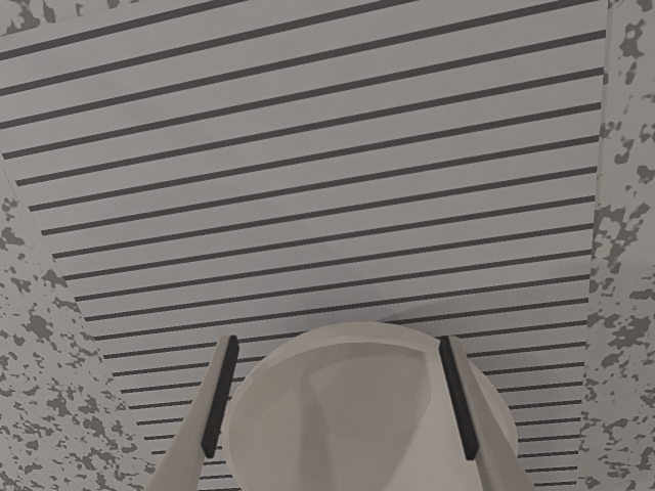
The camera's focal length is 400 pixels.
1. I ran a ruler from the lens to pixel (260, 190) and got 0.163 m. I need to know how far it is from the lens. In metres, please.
0.163 m
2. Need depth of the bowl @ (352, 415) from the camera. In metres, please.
0.202 m
